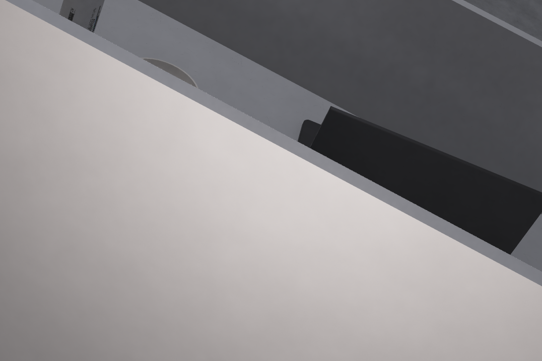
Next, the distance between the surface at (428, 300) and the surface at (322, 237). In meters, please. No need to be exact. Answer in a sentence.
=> My estimate is 0.1 m.
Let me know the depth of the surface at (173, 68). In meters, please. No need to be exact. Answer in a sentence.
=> It's roughly 2.1 m from the lens.
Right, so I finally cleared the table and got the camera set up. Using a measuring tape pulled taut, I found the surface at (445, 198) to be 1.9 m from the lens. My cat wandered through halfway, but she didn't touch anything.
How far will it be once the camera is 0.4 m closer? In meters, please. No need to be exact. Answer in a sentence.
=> Going by the figure you gave, it's 1.5 m.
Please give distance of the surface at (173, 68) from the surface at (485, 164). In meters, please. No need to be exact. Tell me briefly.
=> Straight line: 0.6 m.
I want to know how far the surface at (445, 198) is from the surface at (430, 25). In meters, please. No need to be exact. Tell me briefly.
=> Straight line: 0.4 m.
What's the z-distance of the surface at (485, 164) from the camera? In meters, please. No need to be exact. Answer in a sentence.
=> That's 2.3 m.
